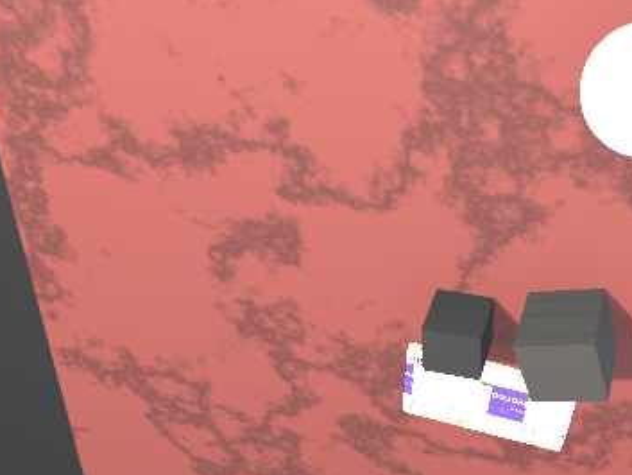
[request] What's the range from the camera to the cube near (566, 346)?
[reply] ~33 cm.
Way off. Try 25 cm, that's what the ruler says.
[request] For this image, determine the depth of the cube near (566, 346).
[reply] 25 cm.
